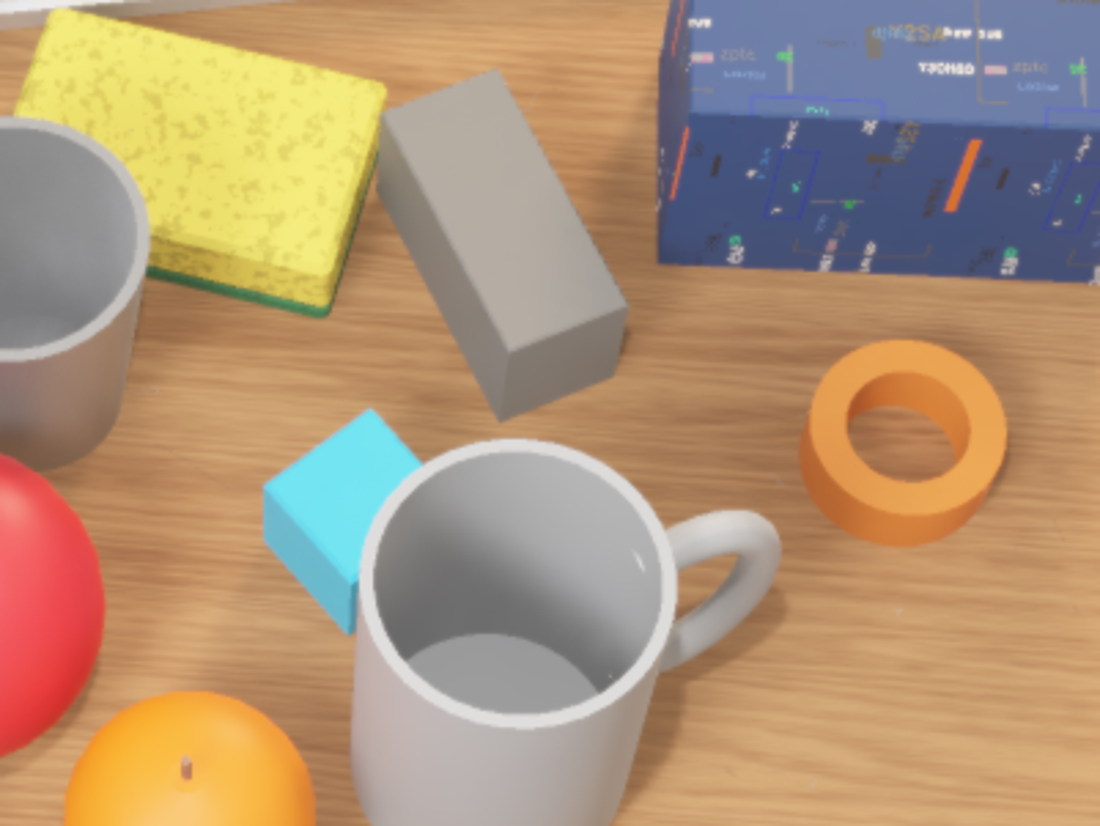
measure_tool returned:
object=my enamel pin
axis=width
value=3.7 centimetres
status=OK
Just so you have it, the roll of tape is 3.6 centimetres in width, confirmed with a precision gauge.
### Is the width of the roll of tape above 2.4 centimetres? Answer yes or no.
yes

